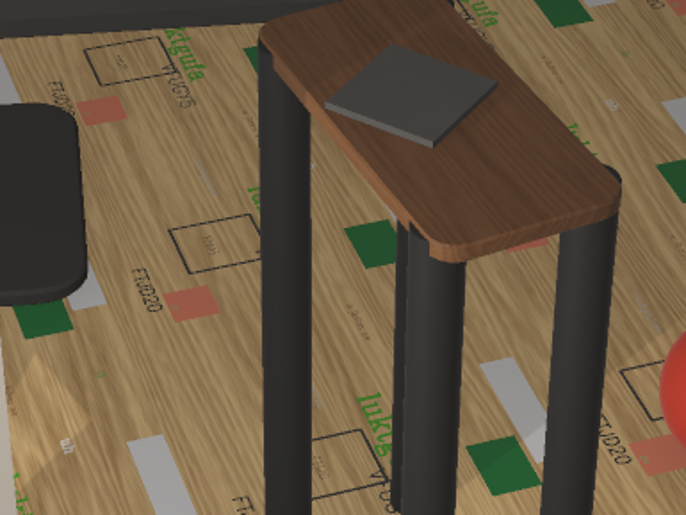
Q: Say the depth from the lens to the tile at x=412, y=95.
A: 1004 millimetres
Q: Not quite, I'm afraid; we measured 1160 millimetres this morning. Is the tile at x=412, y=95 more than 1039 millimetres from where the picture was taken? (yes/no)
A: yes
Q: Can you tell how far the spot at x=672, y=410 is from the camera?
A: 1415 millimetres
